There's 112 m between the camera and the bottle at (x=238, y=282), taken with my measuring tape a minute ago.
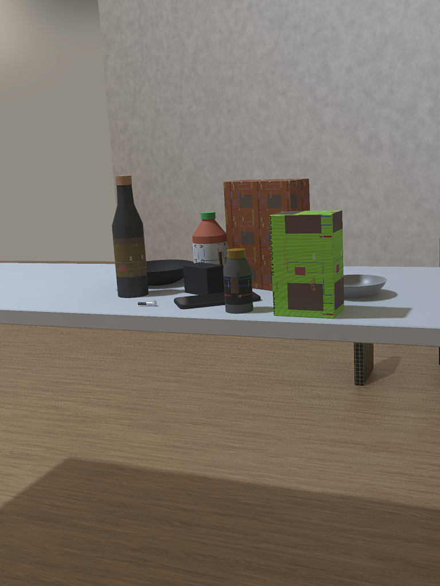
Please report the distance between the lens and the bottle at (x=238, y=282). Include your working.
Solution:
112 m can't be right, so I'll go by the picture.
Actual size ≈ 10.7 cm
Edge pixels: (236, 248), (239, 313)
Size in the image = √((239 − 236)² + (313 − 248)²) = 65 px
Focal length ≈ 680 px
Depth = focal length × actual size / size in the image = 680 × 10.7 / 65 = 111.9 cm
